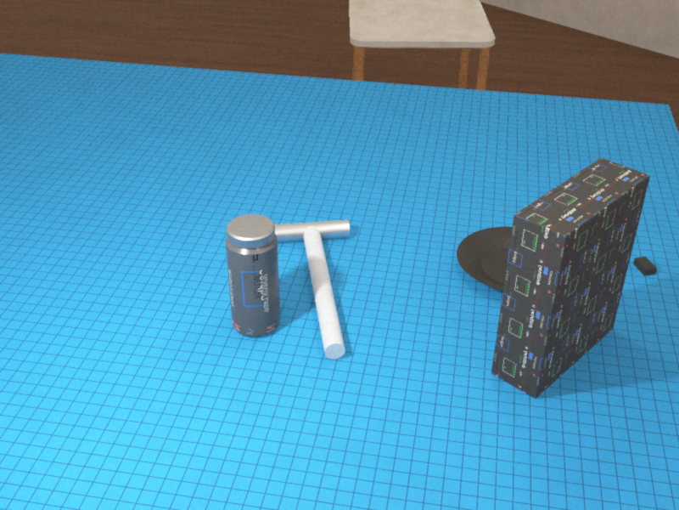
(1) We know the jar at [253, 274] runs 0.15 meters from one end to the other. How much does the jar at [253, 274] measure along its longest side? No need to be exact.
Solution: 0.15 meters.
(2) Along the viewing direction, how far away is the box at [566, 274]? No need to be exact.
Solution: About 0.86 meters.
